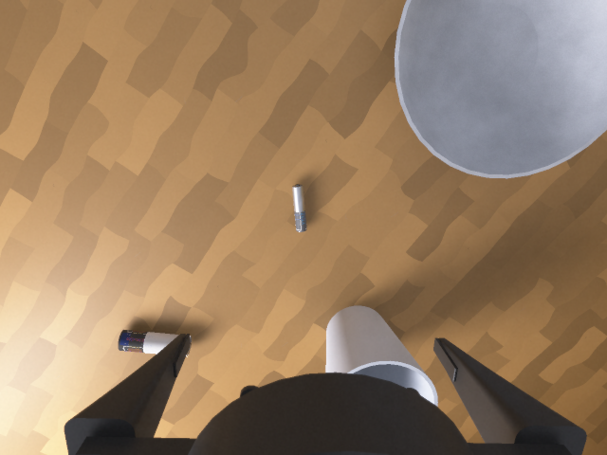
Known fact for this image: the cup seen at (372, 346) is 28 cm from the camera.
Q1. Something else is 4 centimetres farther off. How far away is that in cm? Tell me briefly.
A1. That would be 32 centimetres.

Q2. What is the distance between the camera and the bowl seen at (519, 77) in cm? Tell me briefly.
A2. Measured from the camera, the bowl seen at (519, 77) is 29.5 centimetres away.

